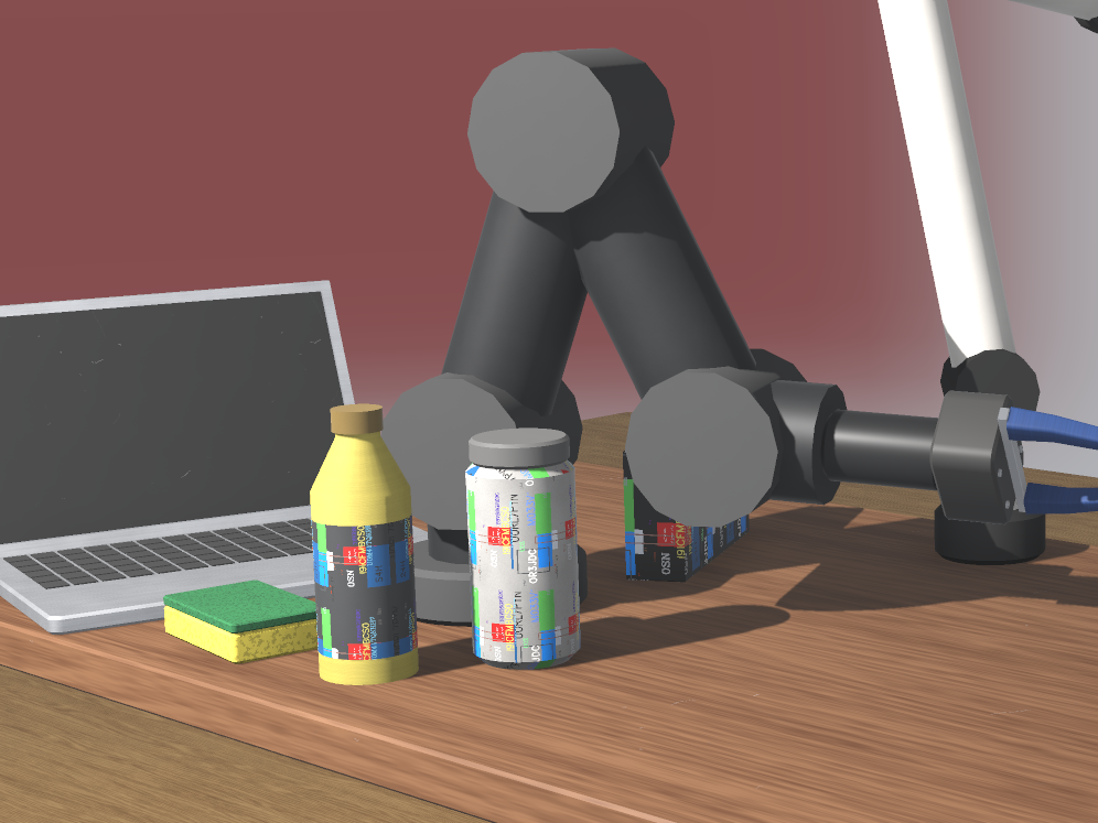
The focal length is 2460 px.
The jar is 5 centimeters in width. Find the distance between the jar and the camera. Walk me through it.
Real size = 5.0 cm, as given
Endpoints: (469, 550), (577, 547)
Apparent size = √((577 − 469)² + (550 − 547)²) = 108 px
Distance from the camera = focal length × real size / apparent size = 2460 × 5.0 / 108 = 113.9 cm
